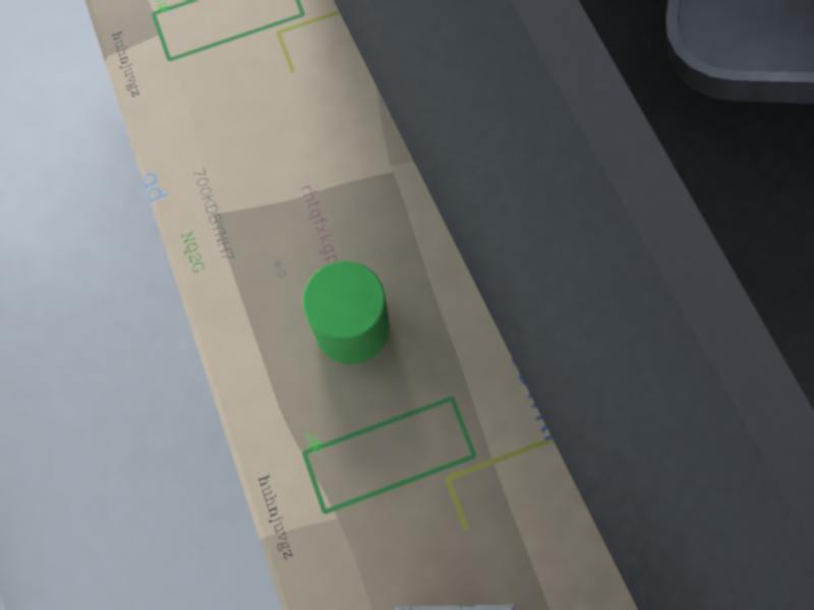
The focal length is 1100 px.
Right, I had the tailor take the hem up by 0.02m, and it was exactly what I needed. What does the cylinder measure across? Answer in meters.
0.02m
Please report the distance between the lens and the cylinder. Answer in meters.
0.32m
